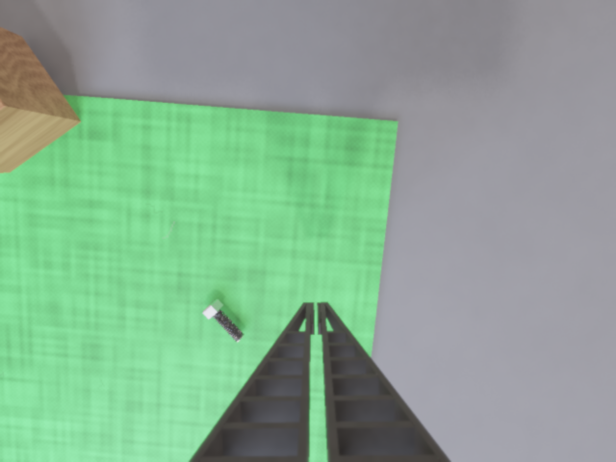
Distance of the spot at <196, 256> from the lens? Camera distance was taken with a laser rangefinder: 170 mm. 170 mm
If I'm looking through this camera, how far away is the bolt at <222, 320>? 168 mm
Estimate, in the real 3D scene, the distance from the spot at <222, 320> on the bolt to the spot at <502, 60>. 160 mm
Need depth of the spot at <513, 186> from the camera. 163 mm
